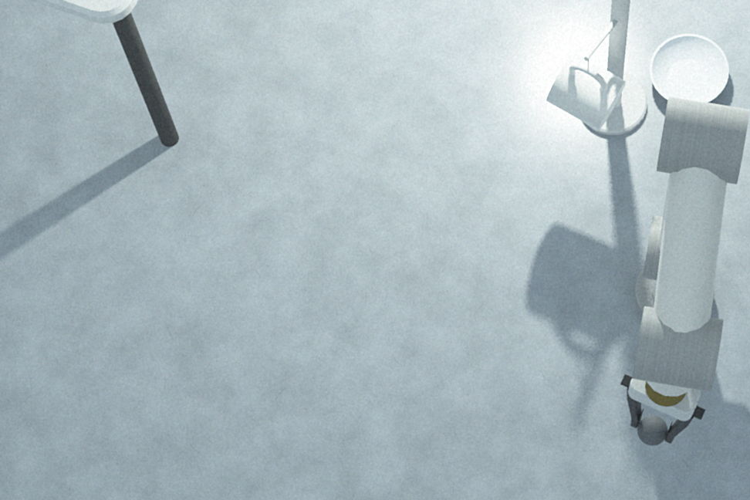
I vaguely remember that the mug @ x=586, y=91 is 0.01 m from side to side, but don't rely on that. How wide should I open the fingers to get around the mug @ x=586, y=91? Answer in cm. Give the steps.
Distance from the camera ≈ 306.6 cm
Edge pixels: (557, 75), (613, 106)
Apparent size = sqrt((613 - 557)^2 + (106 - 75)^2) = 64 px
Focal length ≈ 2220 px
Real size = distance from the camera * apparent size / focal length = 306.6 * 64 / 2220 = 8.8 cm
